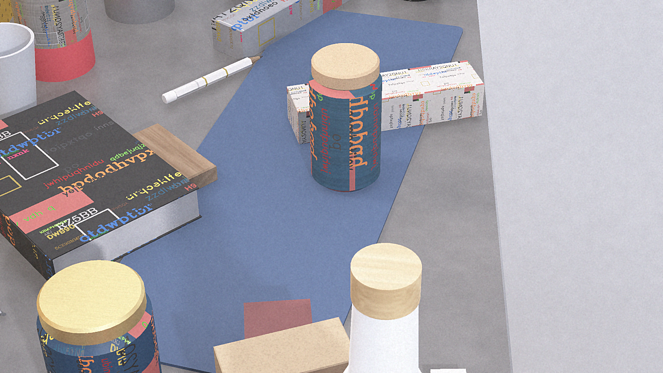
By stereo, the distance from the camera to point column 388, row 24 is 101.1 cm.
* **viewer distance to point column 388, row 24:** 101.1 cm
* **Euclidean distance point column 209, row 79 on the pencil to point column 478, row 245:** 29.3 cm
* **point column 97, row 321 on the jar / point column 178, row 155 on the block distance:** 26.5 cm
